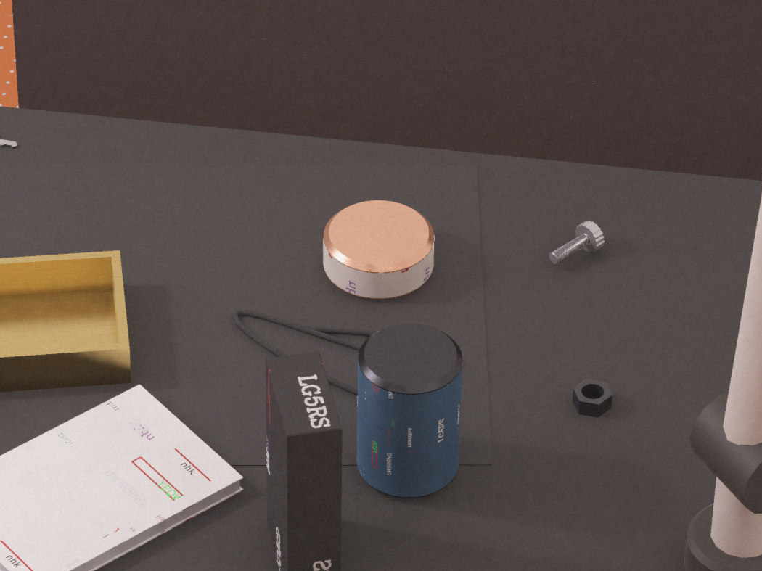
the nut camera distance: 2.76 m
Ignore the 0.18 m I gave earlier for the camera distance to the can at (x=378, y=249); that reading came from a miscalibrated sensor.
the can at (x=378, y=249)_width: 0.08 m
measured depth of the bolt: 2.88 m
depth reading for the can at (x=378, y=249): 2.83 m
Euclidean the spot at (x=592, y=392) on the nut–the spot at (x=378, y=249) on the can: 0.2 m
